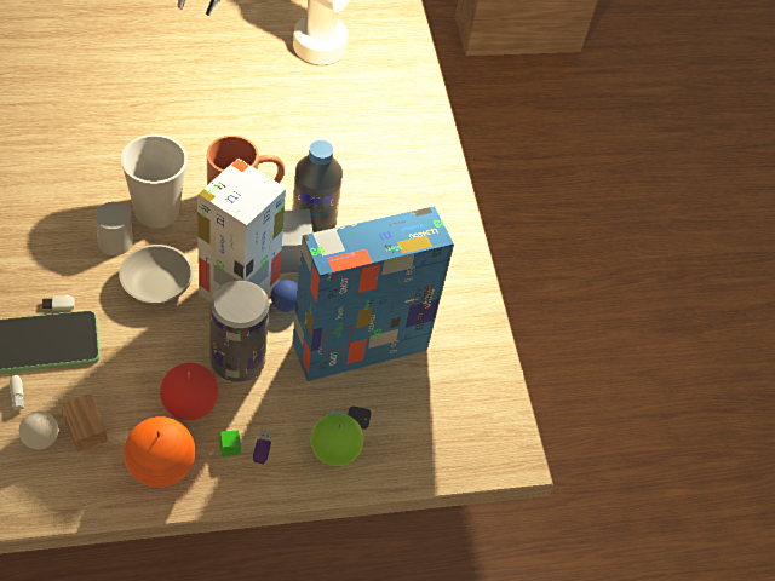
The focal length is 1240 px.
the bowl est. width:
0.09 m
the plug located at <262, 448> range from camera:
1.42 m
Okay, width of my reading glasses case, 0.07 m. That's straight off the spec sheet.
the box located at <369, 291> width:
0.18 m
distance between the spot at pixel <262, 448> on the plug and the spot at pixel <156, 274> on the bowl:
0.28 m
